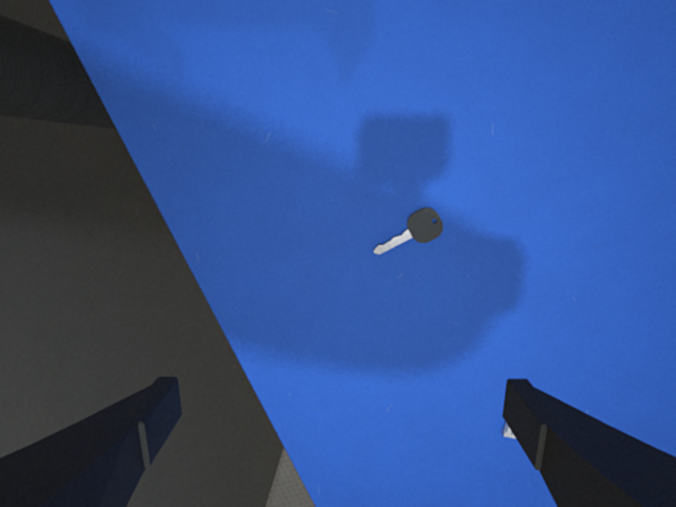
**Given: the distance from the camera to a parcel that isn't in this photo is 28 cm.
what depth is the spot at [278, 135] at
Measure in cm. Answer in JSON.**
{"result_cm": 31}

